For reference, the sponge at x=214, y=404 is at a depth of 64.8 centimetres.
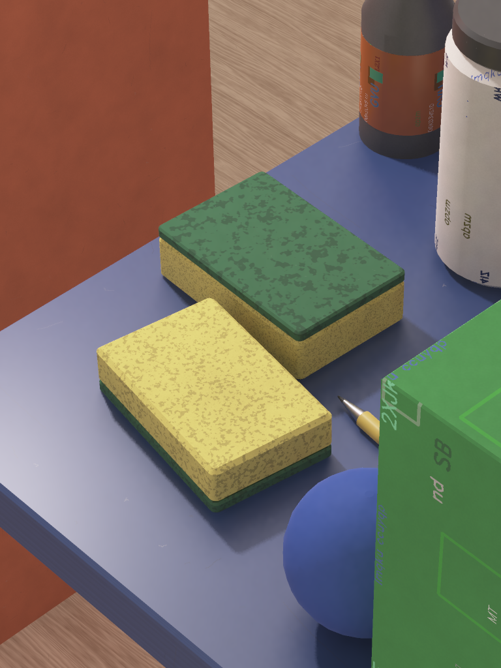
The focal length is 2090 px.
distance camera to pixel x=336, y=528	57.3 centimetres
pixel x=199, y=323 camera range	67.6 centimetres
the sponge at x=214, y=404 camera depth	64.8 centimetres
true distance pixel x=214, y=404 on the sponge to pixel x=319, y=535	8.6 centimetres
